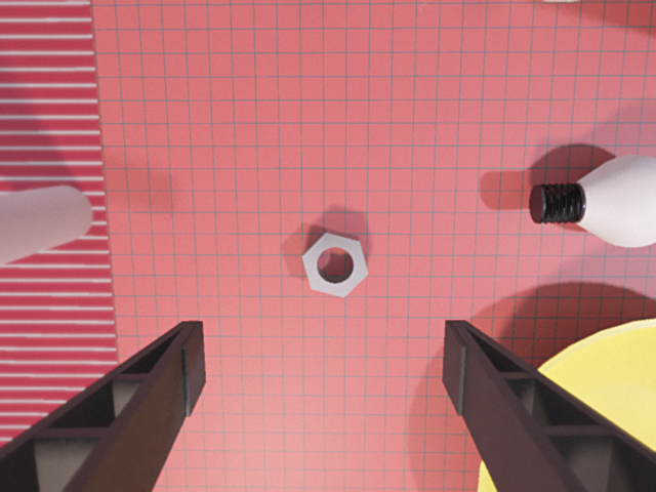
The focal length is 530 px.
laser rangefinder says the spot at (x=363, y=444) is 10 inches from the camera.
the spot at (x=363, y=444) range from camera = 10 inches
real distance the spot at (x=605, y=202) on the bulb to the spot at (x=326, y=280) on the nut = 4.5 inches
